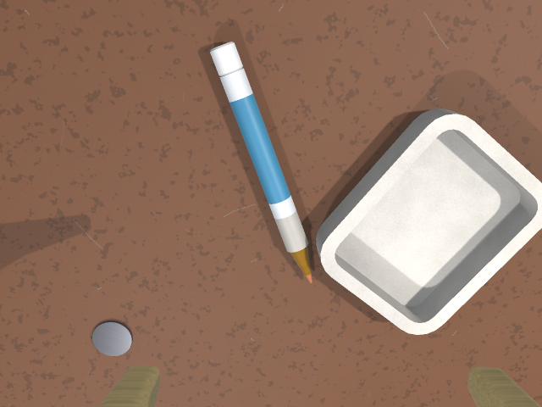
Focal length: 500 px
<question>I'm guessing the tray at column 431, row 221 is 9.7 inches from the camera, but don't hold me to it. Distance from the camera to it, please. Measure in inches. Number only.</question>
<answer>11.3</answer>
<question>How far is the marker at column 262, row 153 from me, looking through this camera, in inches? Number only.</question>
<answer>10.3</answer>
